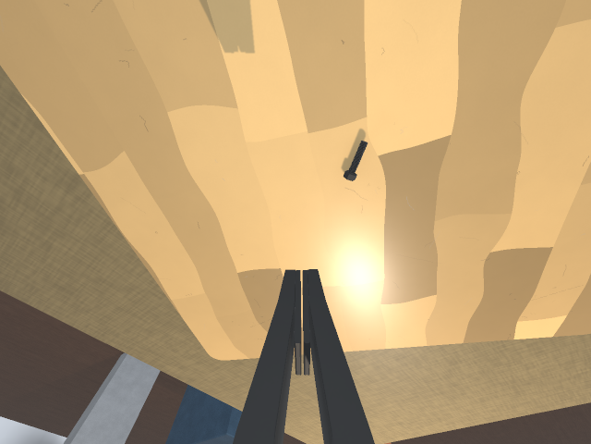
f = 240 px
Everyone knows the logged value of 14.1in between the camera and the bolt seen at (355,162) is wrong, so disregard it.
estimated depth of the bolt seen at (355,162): 6.3in
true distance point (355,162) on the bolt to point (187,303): 8.7in
